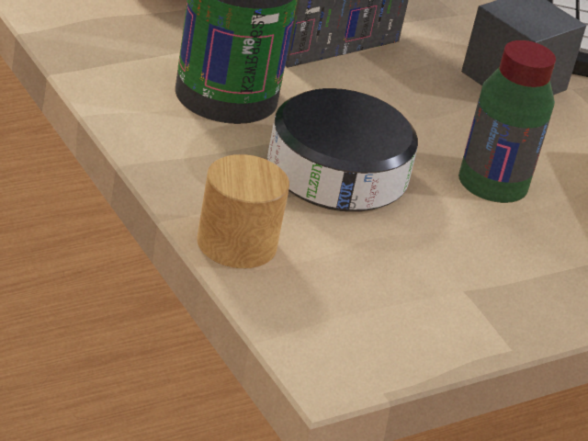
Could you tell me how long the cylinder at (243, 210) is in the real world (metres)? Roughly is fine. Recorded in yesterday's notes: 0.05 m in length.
0.05 m
